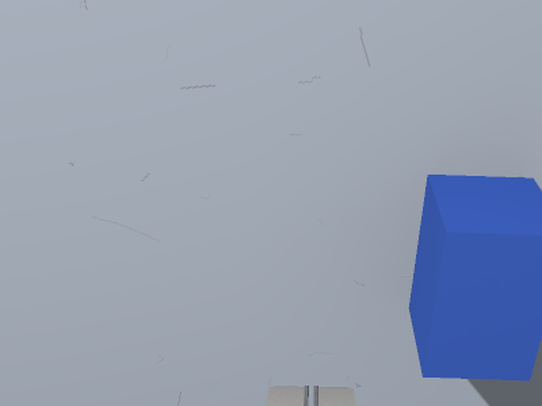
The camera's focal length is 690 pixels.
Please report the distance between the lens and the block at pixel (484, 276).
13.3 centimeters
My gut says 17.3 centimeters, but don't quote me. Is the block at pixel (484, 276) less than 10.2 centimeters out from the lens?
no
